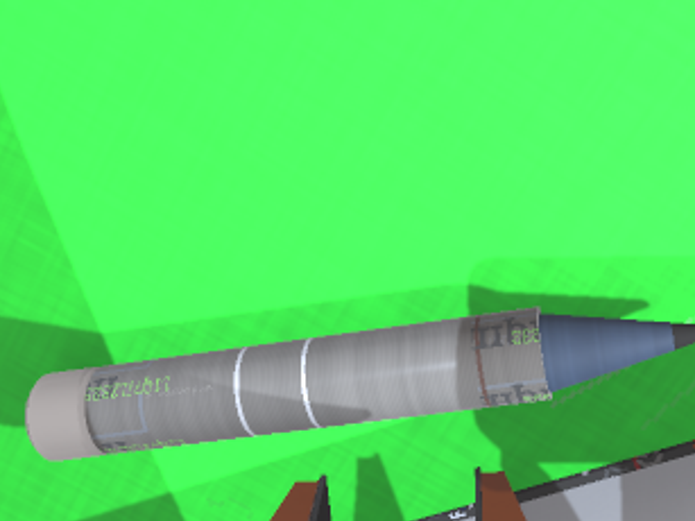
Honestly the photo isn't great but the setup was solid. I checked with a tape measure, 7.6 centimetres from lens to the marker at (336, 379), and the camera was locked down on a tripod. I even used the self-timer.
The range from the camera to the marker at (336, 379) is 7.6 centimetres.
